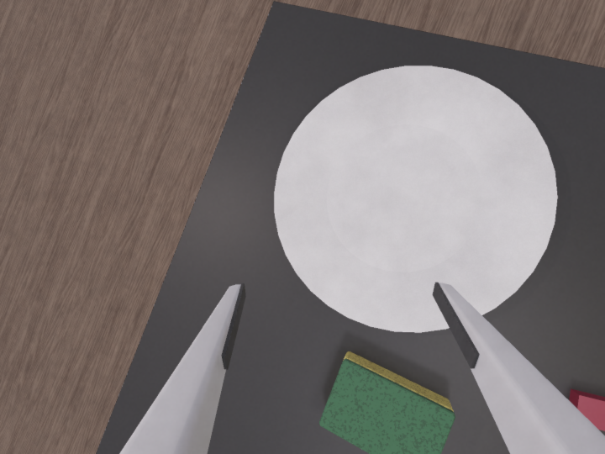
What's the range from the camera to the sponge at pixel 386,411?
265 mm.
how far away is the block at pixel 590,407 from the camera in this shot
243 mm.
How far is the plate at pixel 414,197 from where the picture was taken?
296 mm.
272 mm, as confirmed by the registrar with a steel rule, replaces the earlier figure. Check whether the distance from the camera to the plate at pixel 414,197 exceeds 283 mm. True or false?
False.
